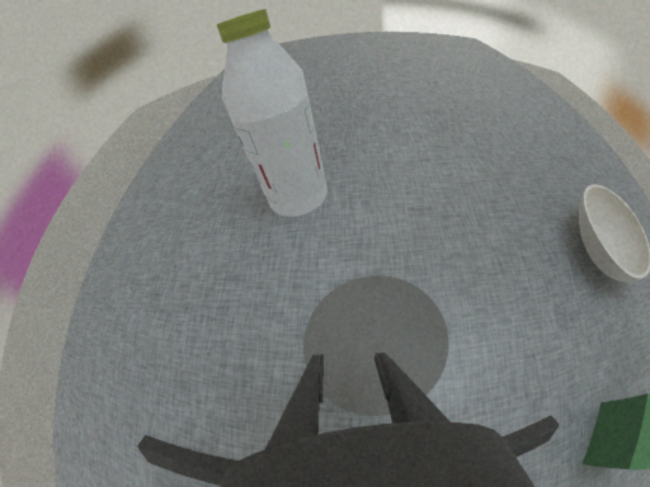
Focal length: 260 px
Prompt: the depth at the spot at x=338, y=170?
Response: 238 millimetres

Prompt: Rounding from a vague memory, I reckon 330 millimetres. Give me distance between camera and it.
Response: 238 millimetres

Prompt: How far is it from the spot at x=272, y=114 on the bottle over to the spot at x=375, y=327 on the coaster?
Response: 143 millimetres

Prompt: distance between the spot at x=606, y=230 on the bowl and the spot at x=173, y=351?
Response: 418 millimetres

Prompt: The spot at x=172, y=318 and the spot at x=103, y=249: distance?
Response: 179 millimetres

